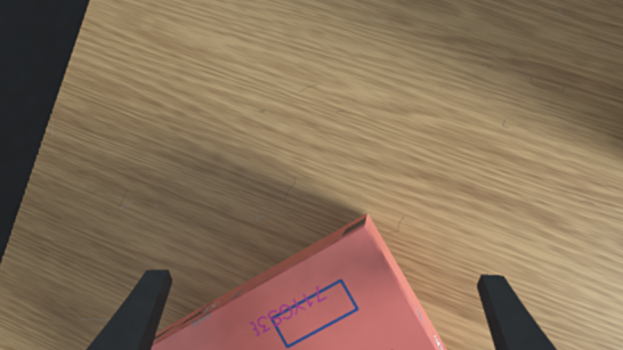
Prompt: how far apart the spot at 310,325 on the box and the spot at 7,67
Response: The distance is about 62.9 centimeters.

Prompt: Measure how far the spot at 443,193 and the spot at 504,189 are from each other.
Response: Approximately 2.5 centimeters.

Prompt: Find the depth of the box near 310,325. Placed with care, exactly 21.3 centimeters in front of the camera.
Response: 21.3 centimeters, as you mentioned.

